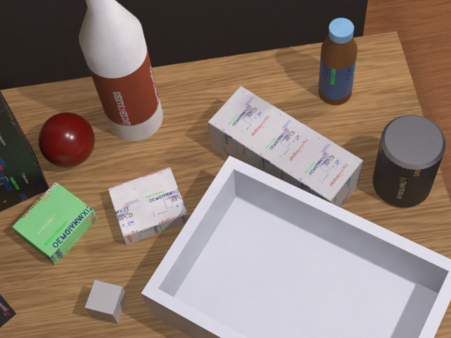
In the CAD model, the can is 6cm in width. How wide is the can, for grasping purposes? No need to estimate: it's 6cm.
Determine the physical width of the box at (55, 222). 7cm wide.
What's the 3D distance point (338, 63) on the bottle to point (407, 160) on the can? I get 14cm.
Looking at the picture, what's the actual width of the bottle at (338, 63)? 4cm wide.
